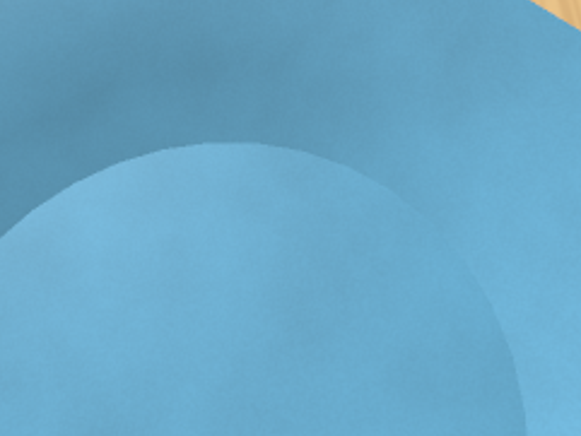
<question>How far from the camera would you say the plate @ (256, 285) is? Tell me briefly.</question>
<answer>Roughly 17.4 centimetres.</answer>
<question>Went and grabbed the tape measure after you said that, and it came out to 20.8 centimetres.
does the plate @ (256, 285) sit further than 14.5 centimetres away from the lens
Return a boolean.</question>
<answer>True</answer>
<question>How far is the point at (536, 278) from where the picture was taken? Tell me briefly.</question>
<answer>19.4 centimetres.</answer>
